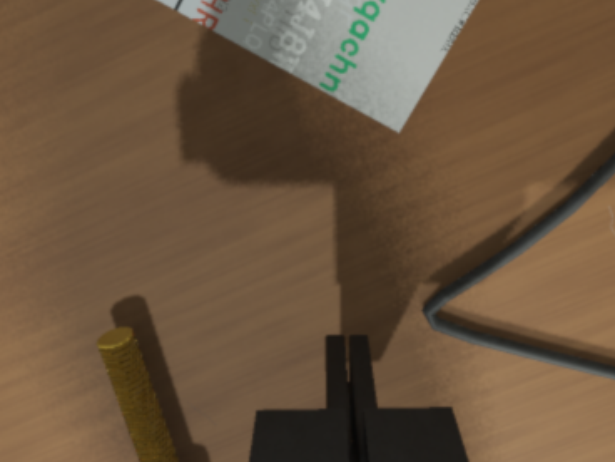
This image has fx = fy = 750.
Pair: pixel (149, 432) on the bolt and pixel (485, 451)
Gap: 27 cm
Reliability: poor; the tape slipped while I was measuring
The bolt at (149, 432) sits 16.5 cm from the camera.
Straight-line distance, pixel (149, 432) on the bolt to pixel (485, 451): 7.7 cm.
